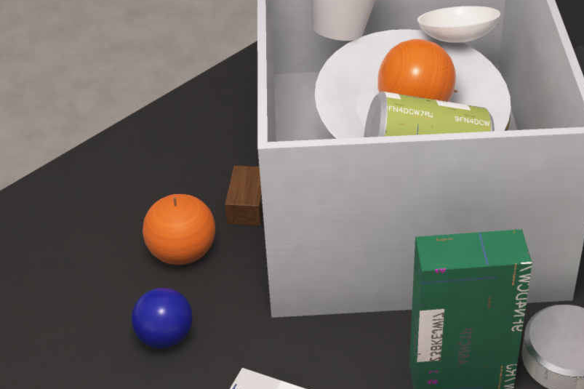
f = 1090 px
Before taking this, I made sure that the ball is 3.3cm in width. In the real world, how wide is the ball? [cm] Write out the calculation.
Real span ≈ 3.3 cm, as given
Answer: 3.3 cm
